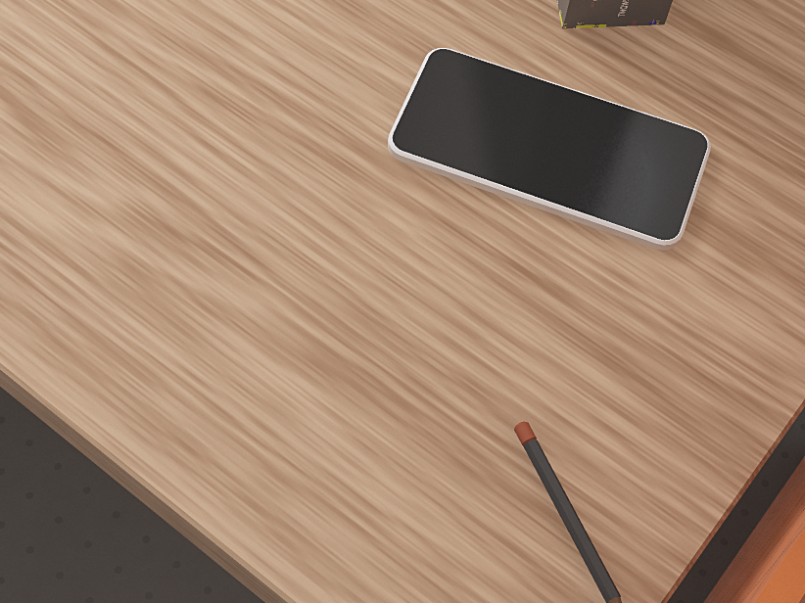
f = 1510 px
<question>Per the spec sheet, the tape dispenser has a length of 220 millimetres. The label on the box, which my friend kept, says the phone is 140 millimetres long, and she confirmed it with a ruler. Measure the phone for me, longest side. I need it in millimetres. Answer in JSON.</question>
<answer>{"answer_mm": 140}</answer>
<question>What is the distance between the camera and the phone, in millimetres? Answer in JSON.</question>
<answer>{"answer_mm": 698}</answer>
